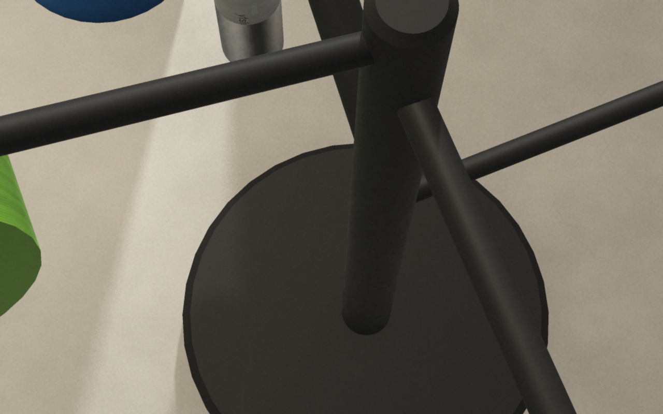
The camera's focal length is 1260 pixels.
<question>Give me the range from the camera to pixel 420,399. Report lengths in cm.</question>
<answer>Measured from the camera, pixel 420,399 is 43.3 centimeters away.</answer>
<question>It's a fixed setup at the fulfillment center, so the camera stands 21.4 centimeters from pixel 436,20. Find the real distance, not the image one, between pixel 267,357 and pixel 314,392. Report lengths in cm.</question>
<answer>The 3D distance between pixel 267,357 and pixel 314,392 comes to 1.9 centimeters.</answer>
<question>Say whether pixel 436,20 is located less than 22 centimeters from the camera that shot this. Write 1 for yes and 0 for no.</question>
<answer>1</answer>
